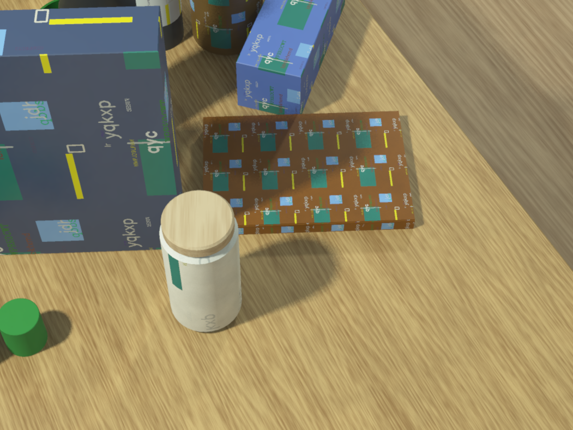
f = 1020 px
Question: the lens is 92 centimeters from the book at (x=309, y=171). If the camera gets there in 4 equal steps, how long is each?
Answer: 23 centimeters

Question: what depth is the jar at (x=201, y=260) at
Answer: 75 centimeters

